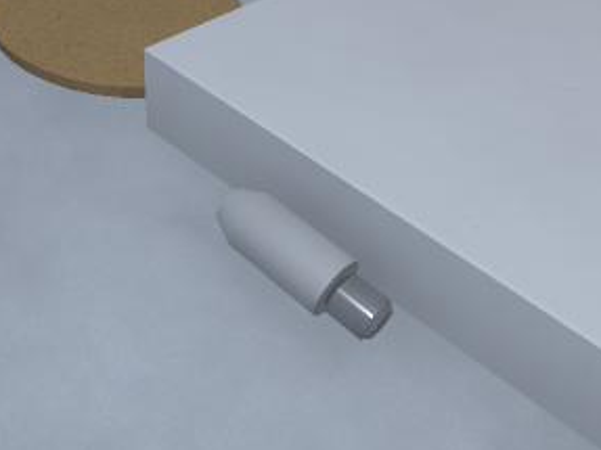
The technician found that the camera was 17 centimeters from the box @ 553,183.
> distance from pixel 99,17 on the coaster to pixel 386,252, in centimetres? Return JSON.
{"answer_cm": 15.9}
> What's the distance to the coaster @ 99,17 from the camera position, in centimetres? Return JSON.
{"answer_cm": 23.6}
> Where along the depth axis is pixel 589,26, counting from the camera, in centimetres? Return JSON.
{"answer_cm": 24.9}
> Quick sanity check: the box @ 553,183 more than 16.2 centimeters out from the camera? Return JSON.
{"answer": true}
